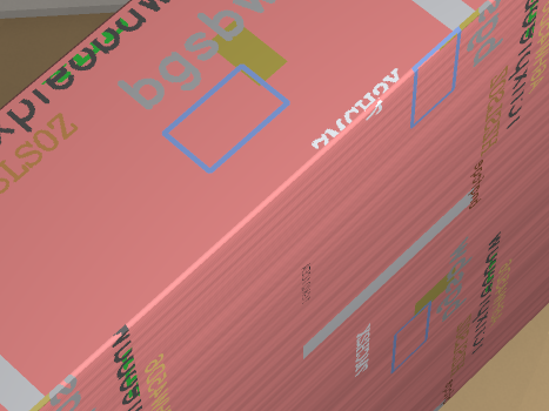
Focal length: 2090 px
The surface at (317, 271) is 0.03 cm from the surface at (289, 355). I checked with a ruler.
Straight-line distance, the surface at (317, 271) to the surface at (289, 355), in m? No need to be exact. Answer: Roughly 0.03 m. The 0.03 cm figure must have the wrong number or unit.
